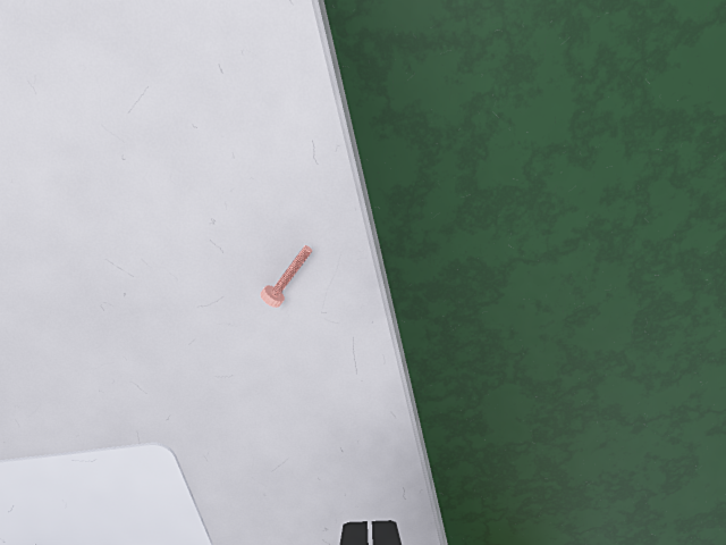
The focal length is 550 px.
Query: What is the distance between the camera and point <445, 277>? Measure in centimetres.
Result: 114.3 centimeters
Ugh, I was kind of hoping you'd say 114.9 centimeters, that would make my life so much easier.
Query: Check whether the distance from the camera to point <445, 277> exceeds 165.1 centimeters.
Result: no
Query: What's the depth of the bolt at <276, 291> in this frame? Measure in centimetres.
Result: 22.3 centimeters
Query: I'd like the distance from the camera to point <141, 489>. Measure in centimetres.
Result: 28.1 centimeters
